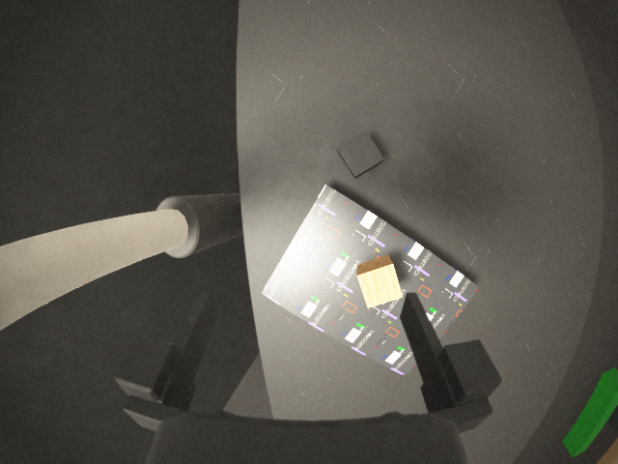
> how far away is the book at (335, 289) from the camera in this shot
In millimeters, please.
294 mm
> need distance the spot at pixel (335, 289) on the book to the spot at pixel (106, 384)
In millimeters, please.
533 mm
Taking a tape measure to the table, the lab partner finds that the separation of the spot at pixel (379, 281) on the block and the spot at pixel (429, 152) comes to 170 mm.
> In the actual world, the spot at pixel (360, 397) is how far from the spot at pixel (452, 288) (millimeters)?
232 mm
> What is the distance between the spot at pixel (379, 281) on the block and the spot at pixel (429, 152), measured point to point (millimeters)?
170 mm
